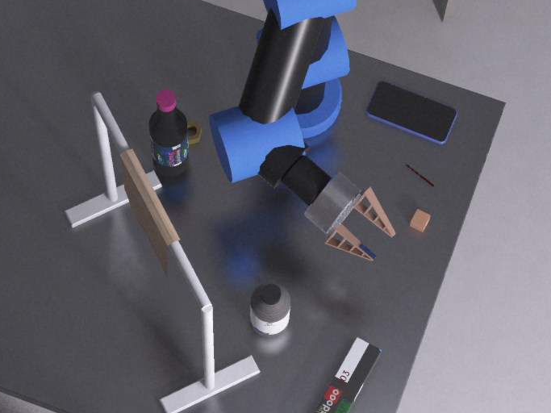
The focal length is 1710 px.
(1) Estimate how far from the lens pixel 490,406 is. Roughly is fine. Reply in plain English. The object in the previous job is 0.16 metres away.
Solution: The range from the camera to pixel 490,406 is 3.3 metres.
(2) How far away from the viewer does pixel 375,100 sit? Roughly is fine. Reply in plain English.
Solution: The distance from the camera to pixel 375,100 is 2.8 metres.
